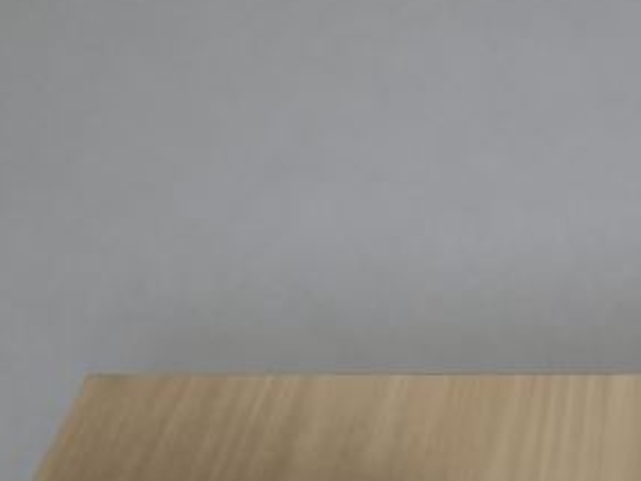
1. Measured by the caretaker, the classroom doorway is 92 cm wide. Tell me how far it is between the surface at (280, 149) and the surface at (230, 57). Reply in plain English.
In the real scene, the surface at (280, 149) and the surface at (230, 57) are separated by 39.9 cm, point to point.
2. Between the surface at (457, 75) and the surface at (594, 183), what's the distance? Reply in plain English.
From the surface at (457, 75) to the surface at (594, 183) it is 41.3 cm.
